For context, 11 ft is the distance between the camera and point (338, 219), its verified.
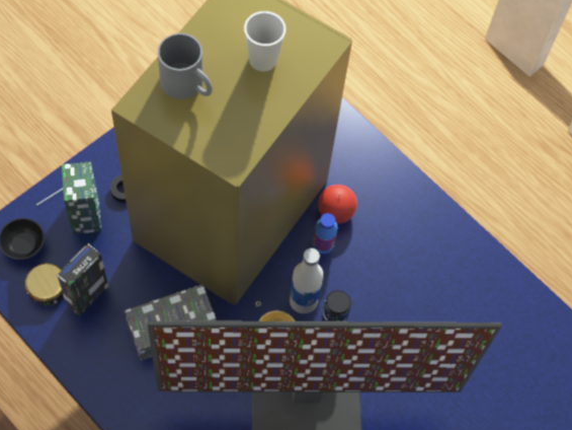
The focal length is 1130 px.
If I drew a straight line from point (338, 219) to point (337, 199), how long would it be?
Approximately 0.2 ft.
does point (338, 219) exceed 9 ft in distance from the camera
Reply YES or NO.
YES.
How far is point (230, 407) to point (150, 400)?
Approximately 0.7 ft.
